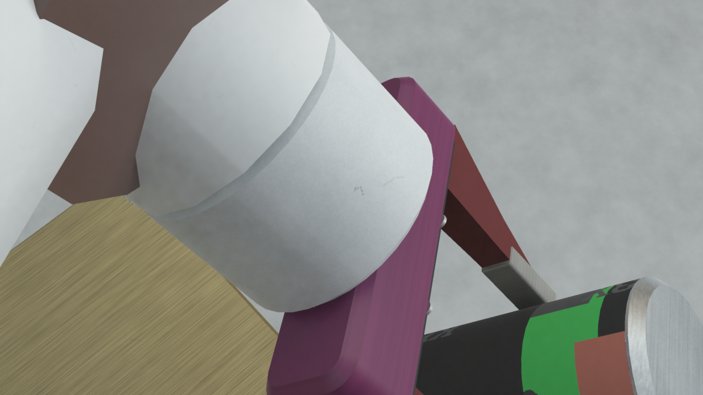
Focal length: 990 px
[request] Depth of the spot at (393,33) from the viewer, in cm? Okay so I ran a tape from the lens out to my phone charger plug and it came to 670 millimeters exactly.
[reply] About 159.5 centimeters.
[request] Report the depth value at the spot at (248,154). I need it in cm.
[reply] About 23.7 centimeters.
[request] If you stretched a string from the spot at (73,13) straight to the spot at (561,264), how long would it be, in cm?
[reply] About 129.4 centimeters.
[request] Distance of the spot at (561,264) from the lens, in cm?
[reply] About 142.1 centimeters.
